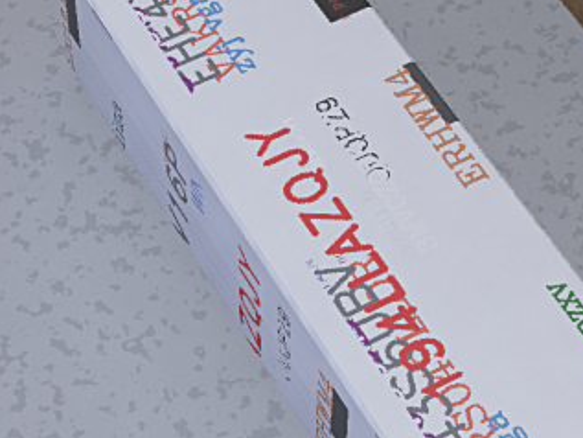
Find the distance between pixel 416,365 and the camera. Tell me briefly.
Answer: Close to 0.358 meters.
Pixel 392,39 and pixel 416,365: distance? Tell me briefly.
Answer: Somewhere around 0.071 meters.
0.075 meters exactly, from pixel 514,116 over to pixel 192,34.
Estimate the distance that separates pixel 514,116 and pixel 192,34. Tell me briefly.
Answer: 0.075 meters
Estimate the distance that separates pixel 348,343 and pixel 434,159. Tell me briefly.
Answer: Straight line: 0.043 meters.
